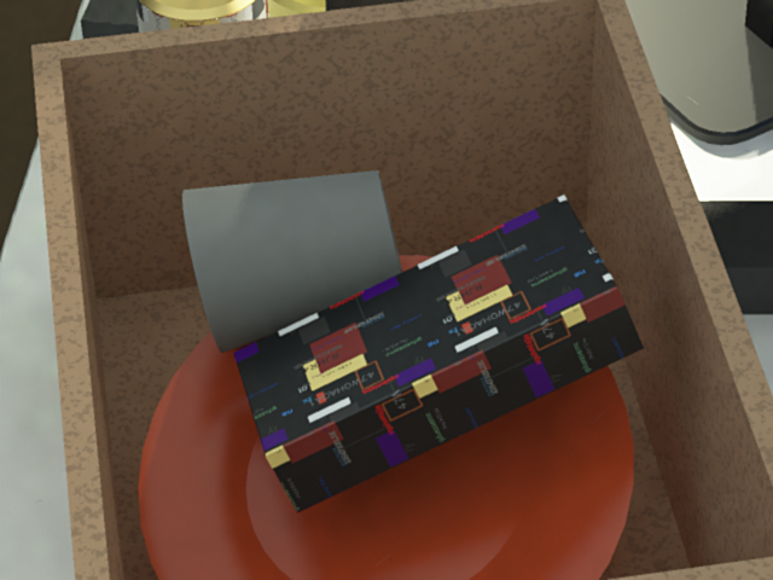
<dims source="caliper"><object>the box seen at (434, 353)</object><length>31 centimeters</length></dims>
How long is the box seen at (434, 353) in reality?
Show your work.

True span: about 31.0 cm (from the question)
There's nothing to calculate: the length is 31.0 cm.
